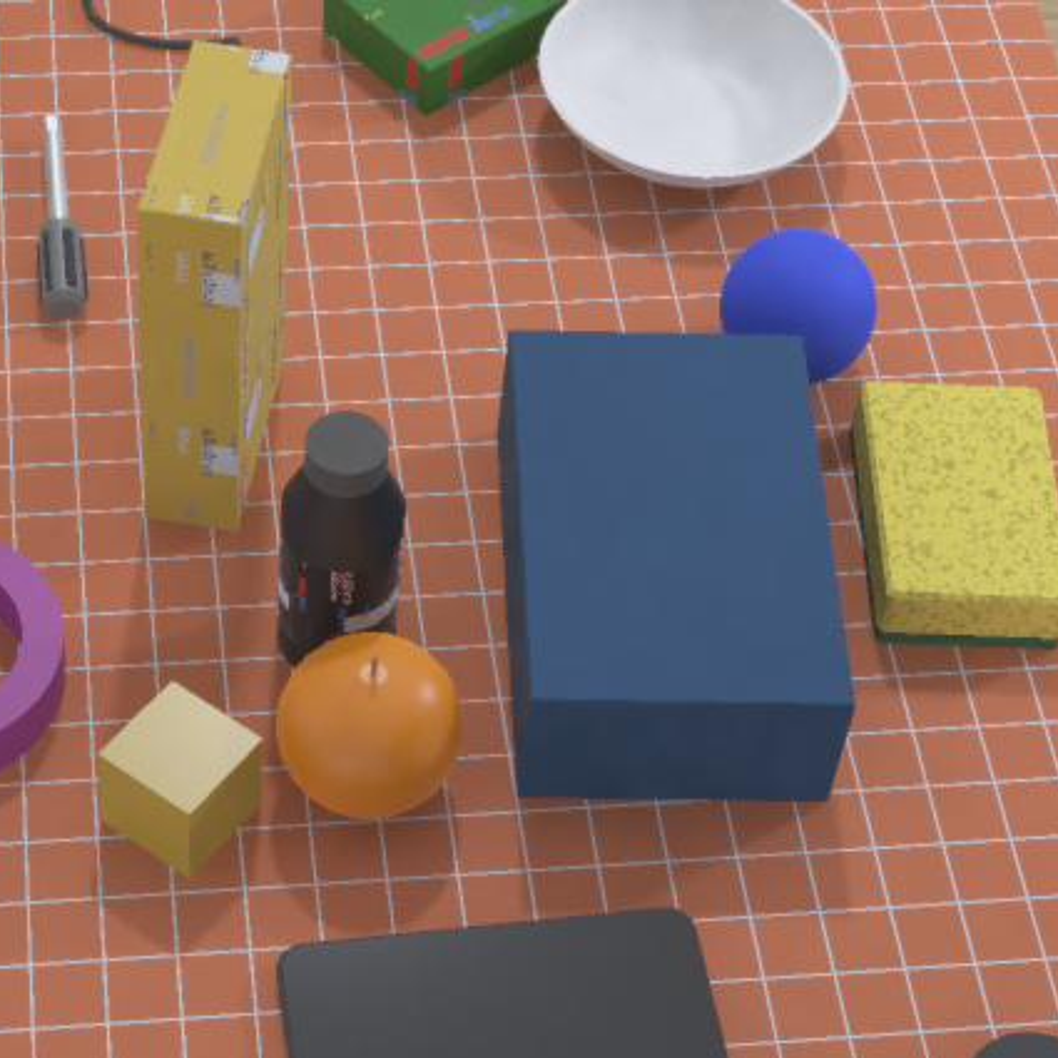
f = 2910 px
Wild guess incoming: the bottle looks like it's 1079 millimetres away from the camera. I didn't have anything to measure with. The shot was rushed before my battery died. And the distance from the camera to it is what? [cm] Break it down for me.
True size ≈ 4.4 cm
Endpoints: (279, 537), (401, 541)
Size in the image = √((401 − 279)² + (541 − 537)²) = 122 px
Depth = focal length × true size ÷ size in the image = 2910 × 4.4 ÷ 122 = 105.0 cm
